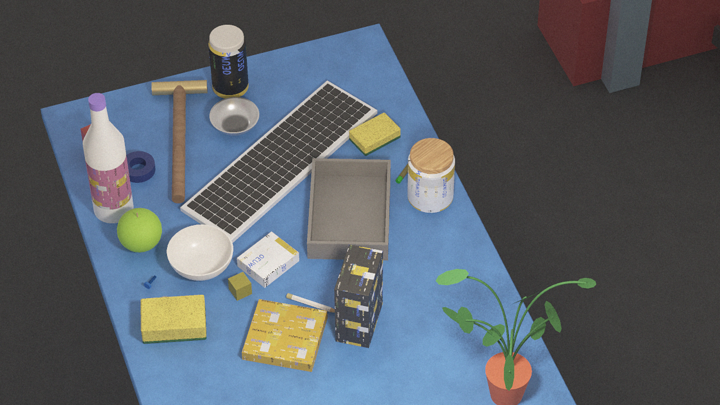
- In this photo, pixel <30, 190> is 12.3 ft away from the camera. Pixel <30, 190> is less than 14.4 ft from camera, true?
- Yes
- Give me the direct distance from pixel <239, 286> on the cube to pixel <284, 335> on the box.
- 0.3 ft
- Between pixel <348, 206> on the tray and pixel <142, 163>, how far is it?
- 1.1 ft
